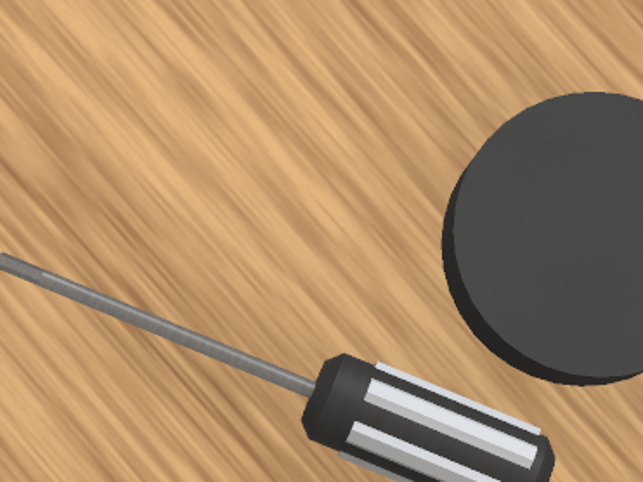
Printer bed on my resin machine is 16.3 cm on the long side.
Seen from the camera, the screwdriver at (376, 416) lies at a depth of 51.8 cm.
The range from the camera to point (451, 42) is 55.2 cm.
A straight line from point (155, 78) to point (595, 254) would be 10.2 cm long.
